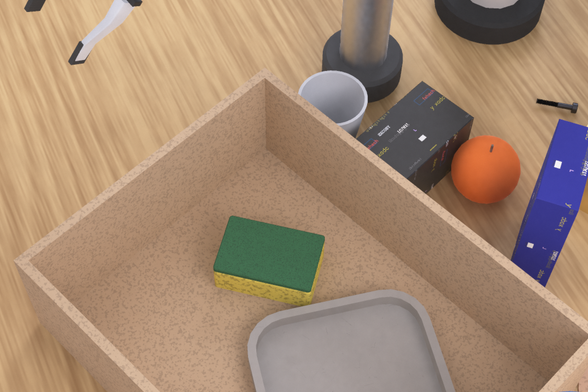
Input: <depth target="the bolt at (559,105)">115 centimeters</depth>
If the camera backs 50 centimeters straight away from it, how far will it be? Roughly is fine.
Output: 165 centimeters
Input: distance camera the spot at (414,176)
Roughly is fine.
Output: 103 centimeters
